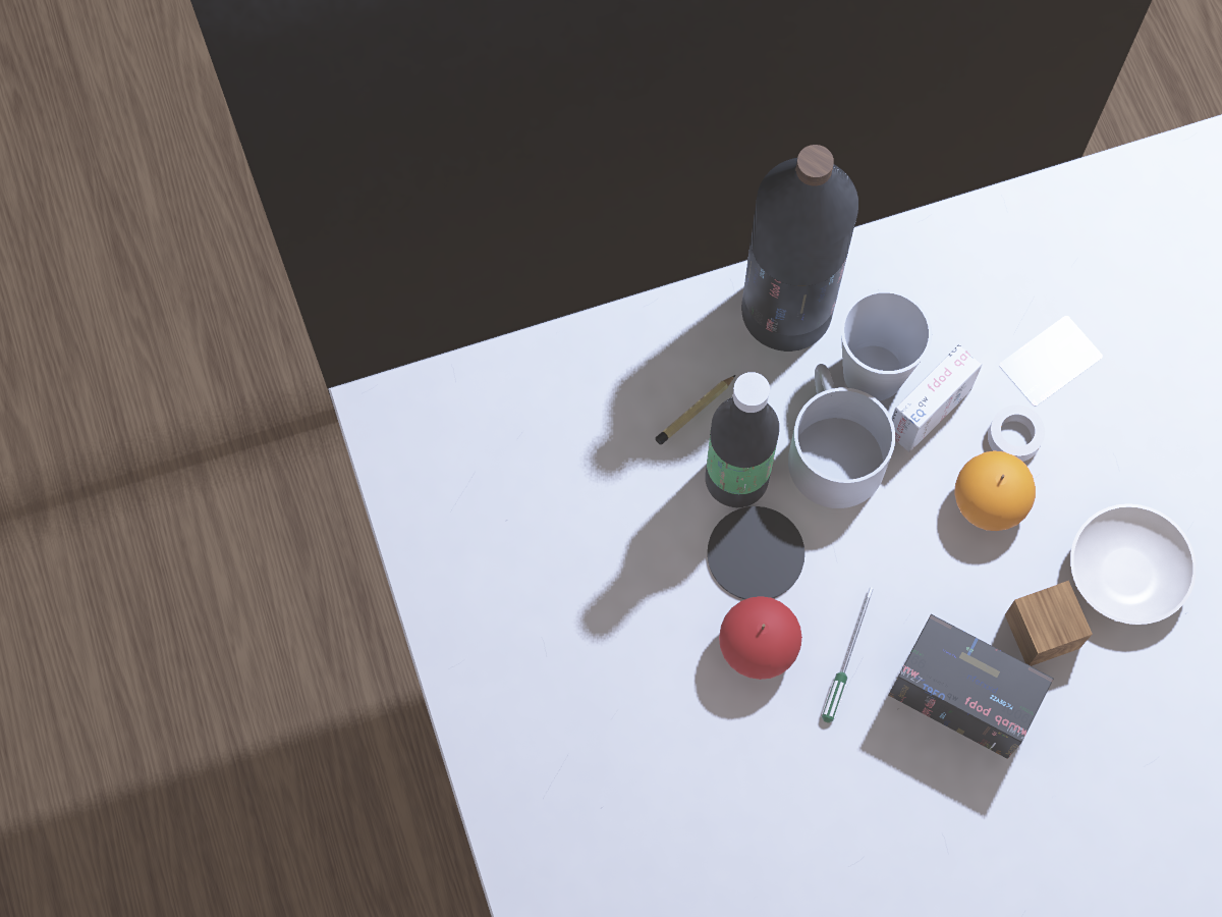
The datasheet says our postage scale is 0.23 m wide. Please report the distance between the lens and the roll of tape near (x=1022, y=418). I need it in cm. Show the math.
Actual size ≈ 5.0 cm
Edge pixels: (992, 422), (1043, 440)
Apparent size = √((1043 − 992)² + (440 − 422)²) = 54 px
Focal length ≈ 2150 px
Distance from the camera = focal length × actual size / apparent size = 2150 × 5.0 / 54 = 199.1 cm
